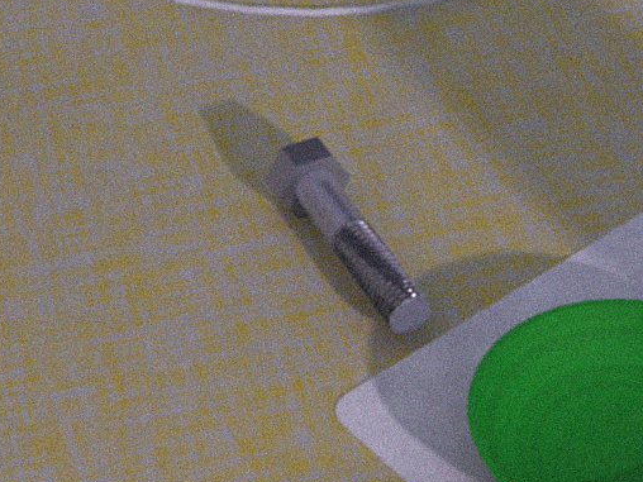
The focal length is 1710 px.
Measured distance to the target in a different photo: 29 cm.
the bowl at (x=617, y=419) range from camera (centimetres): 68.2
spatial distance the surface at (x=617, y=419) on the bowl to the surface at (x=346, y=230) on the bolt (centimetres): 14.6
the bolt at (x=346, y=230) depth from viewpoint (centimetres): 74.5
